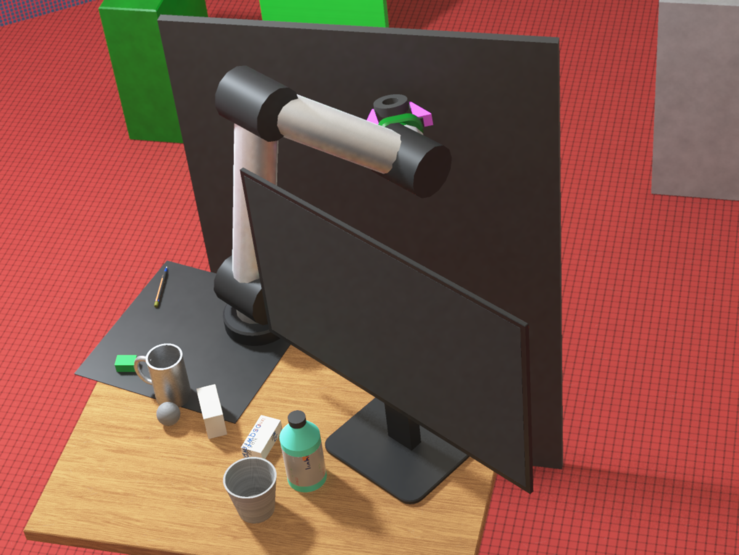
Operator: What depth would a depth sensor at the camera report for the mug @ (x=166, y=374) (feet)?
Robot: 9.1
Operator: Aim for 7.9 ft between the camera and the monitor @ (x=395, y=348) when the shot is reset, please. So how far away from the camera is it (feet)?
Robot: 8.2
